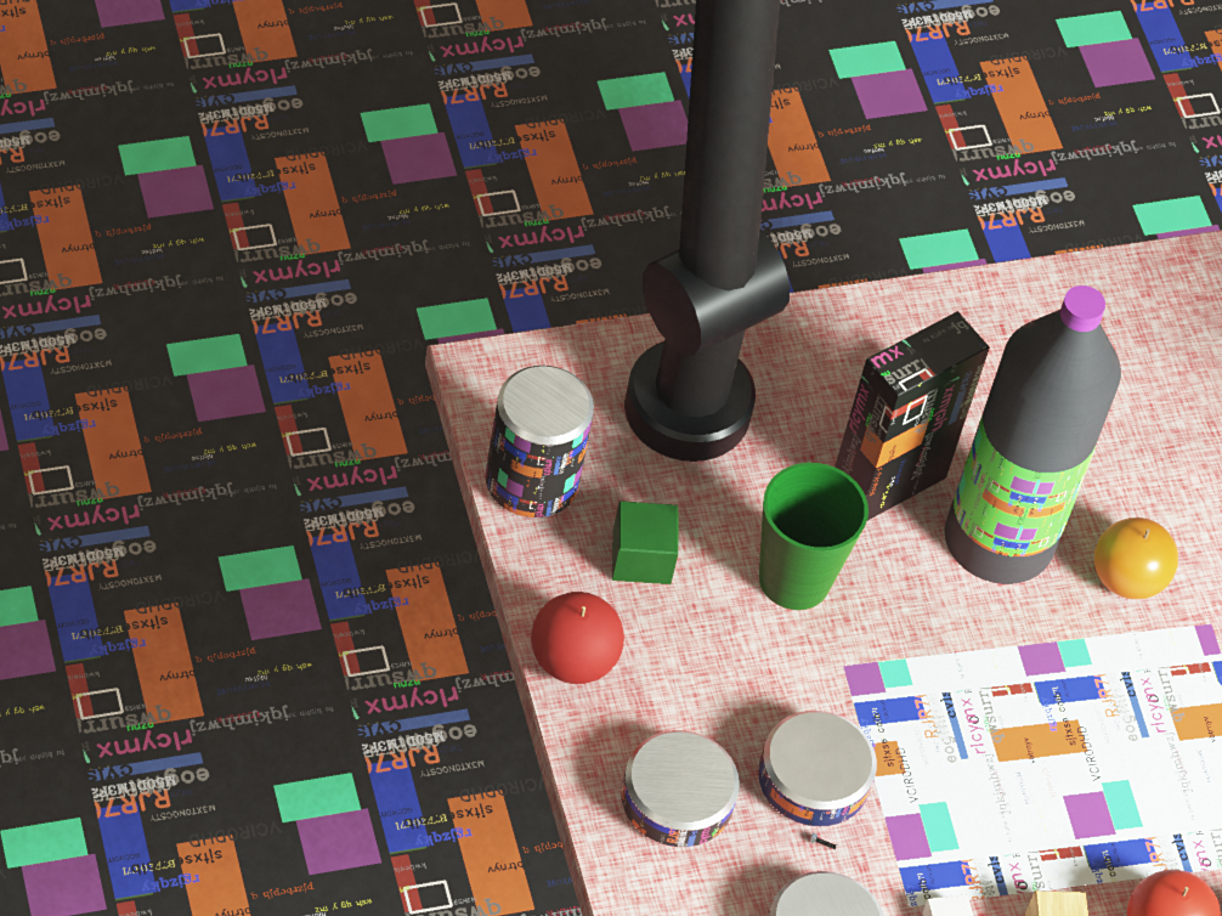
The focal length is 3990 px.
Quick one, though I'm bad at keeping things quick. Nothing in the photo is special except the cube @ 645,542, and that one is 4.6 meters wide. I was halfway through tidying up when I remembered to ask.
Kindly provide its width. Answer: Roughly 0.05 meters. The 4.6 meters figure must have the wrong number or unit.
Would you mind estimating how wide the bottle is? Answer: I'd put it at 0.09 meters.
